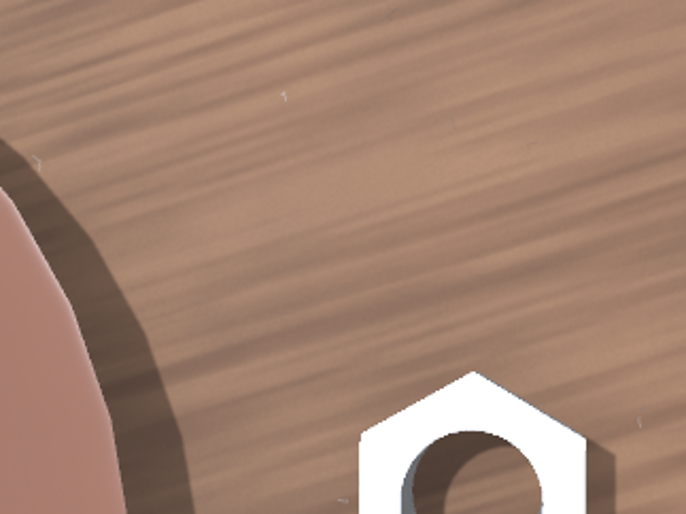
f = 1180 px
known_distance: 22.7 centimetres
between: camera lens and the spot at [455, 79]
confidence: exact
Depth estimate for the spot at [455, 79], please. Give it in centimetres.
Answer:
22.7
